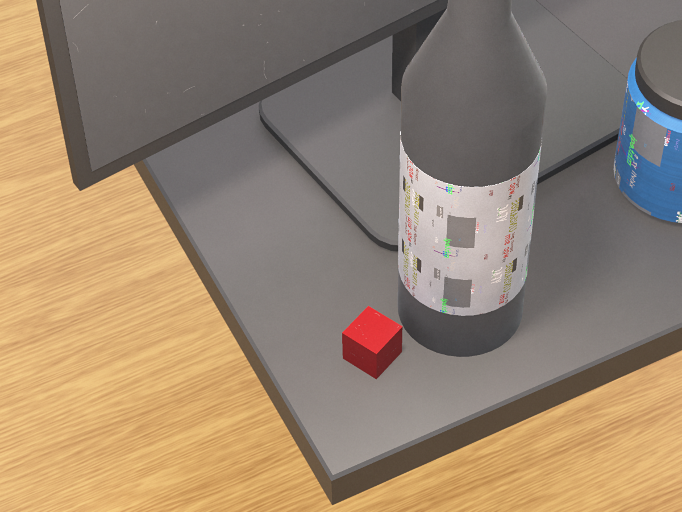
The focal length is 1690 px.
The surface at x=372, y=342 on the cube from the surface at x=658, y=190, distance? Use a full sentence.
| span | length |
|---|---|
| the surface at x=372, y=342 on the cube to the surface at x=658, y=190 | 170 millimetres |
The straight-line distance between the surface at x=372, y=342 on the cube and the surface at x=658, y=190 is 170 millimetres.
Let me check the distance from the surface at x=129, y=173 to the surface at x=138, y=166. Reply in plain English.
Straight-line distance, the surface at x=129, y=173 to the surface at x=138, y=166: 792 millimetres.
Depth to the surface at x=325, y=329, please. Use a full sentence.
Seen from the camera, the surface at x=325, y=329 lies at a depth of 826 millimetres.
